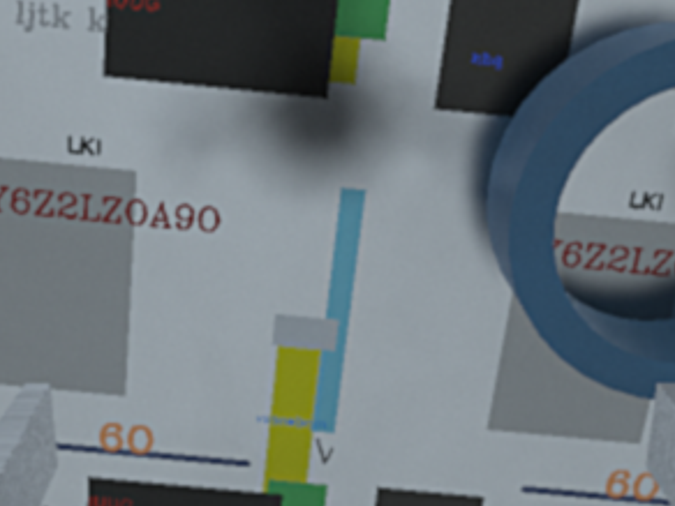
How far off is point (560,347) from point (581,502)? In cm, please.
That's roughly 7.4 centimeters.
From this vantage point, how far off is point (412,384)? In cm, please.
Maybe 24.6 centimeters.
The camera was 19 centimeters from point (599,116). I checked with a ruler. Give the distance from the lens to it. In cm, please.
It's 19 centimeters away.
